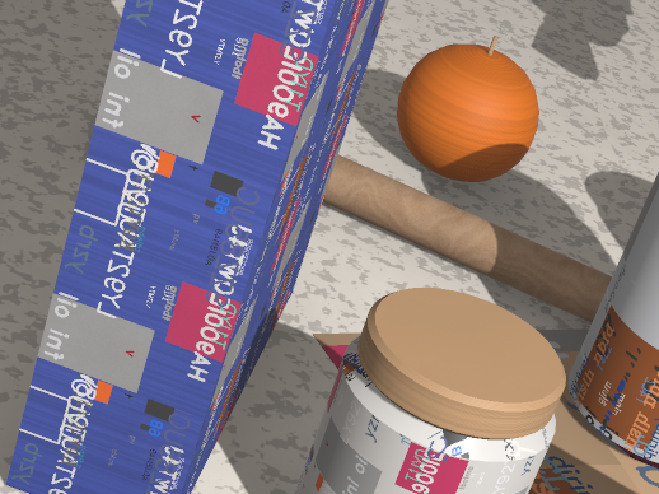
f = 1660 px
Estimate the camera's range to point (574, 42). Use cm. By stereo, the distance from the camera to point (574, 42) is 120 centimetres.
120 centimetres.

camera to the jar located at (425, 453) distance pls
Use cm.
55 centimetres.

